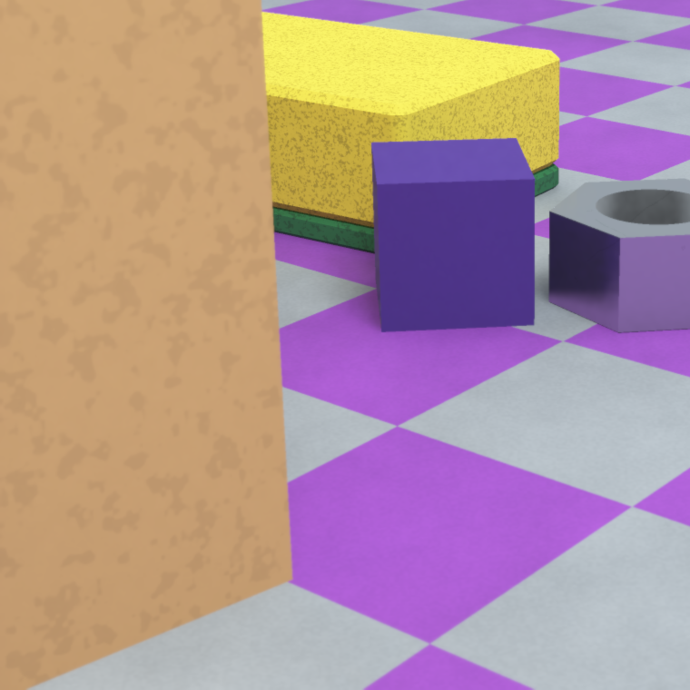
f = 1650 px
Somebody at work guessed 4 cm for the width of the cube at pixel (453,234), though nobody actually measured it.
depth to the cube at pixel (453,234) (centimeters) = 32.7
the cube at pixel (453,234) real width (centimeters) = 3.2
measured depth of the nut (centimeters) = 32.8
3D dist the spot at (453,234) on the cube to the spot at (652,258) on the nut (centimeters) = 4
